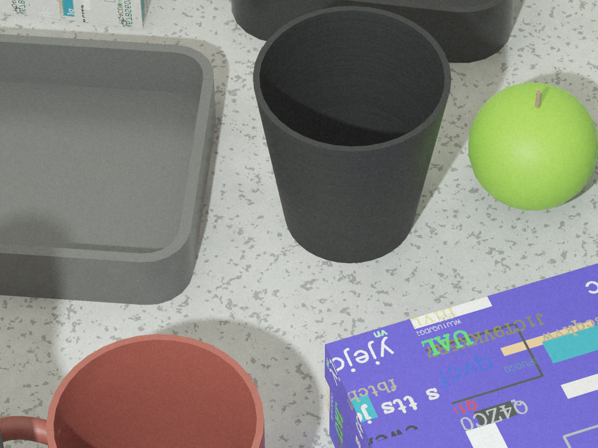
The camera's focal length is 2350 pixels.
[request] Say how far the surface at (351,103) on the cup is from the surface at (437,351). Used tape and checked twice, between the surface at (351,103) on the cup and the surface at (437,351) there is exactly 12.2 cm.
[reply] 12.2 cm.
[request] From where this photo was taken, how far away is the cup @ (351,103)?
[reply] ~81.8 cm.
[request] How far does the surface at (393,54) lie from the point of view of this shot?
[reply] ~79.8 cm.
